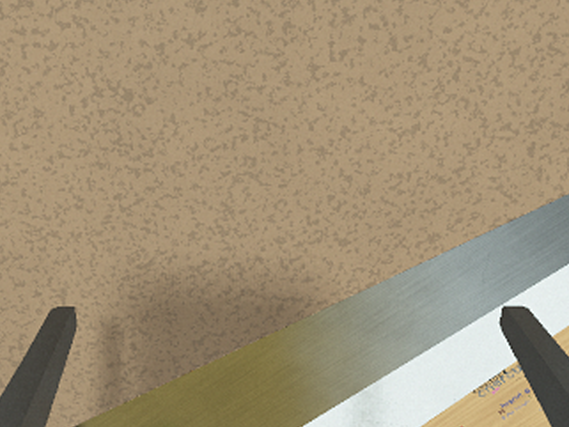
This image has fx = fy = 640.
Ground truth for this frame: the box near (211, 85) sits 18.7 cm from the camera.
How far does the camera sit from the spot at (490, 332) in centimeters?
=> 35.1
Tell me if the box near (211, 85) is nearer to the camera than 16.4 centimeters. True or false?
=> false
